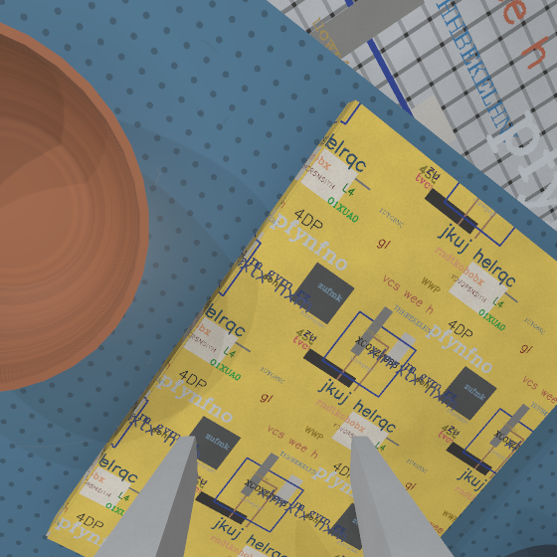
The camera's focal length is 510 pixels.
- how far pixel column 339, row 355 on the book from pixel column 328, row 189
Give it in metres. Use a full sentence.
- A string stretched from pixel column 339, row 355 on the book to pixel column 328, row 189 would measure 0.071 m.
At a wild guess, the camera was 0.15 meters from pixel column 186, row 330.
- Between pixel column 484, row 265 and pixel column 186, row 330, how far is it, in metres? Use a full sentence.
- Pixel column 186, row 330 and pixel column 484, row 265 are 0.132 m apart.
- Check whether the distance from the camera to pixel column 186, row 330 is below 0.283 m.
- Yes.
